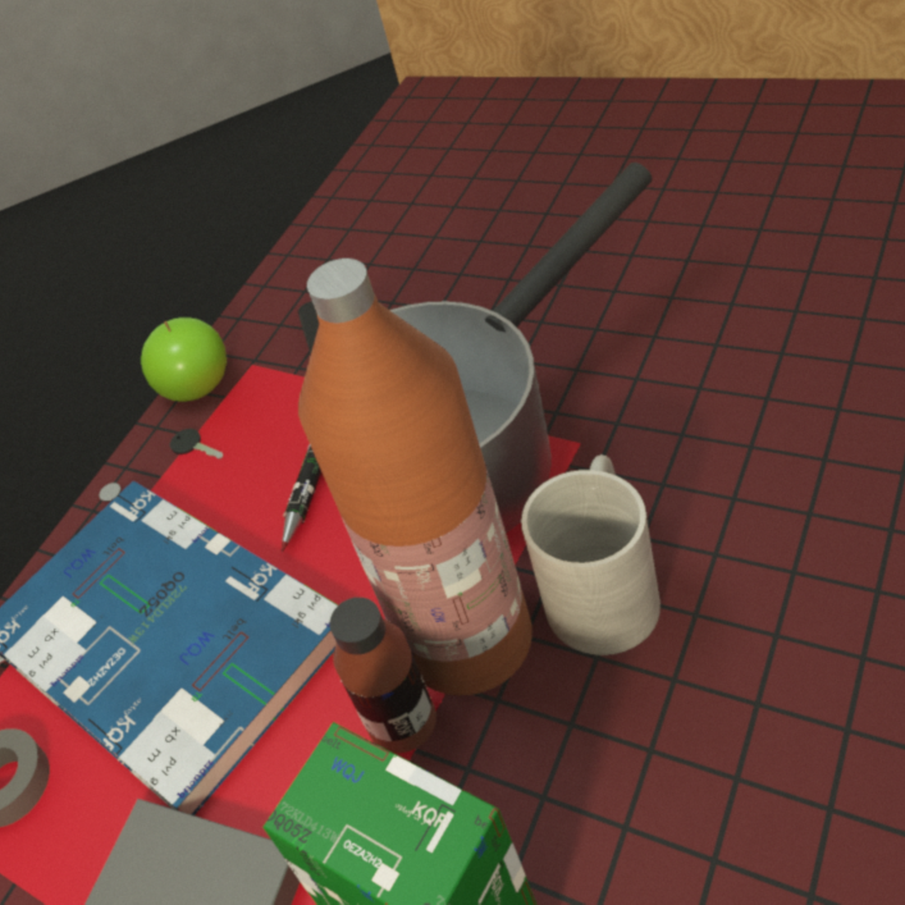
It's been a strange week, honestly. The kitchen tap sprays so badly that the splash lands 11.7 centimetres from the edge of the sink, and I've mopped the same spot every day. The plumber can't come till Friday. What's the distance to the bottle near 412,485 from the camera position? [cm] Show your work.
Real size ≈ 8.3 cm
Endpoints: (338, 506), (479, 445)
Size in pixels = √((479 − 338)² + (506 − 445)²) = 154 px
Focal length ≈ 1110 px
Distance from the camera = focal length × real size / size in pixels = 1110 × 8.3 / 154 = 59.8 cm
